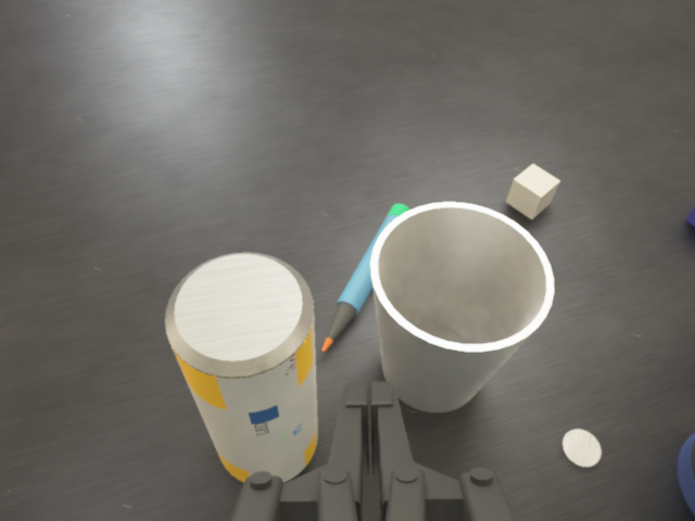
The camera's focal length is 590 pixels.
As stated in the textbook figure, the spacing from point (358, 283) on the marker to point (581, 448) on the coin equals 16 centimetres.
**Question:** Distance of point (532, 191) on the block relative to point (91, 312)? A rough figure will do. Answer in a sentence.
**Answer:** I get 31 centimetres.

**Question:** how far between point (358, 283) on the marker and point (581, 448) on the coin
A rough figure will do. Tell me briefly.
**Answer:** According to the information above, 16 centimetres.

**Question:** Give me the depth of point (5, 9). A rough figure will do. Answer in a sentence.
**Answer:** The camera is 57 centimetres from point (5, 9).

